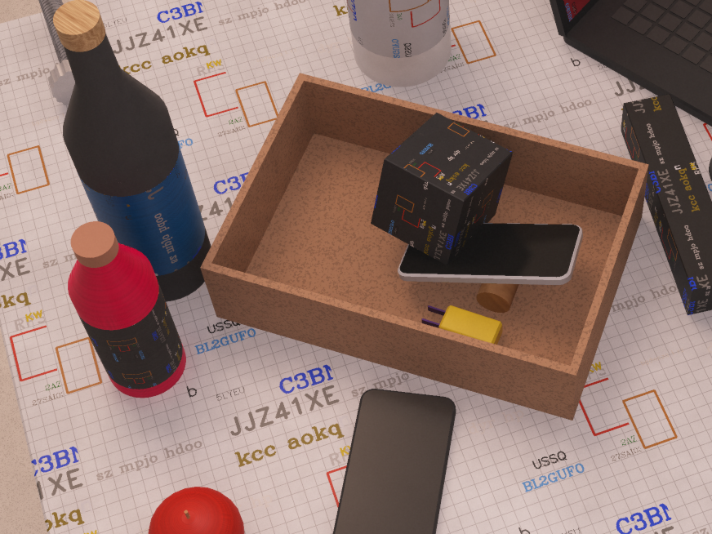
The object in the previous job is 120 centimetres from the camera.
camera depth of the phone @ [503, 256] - 119.3 centimetres
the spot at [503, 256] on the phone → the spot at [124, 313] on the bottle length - 29.7 centimetres
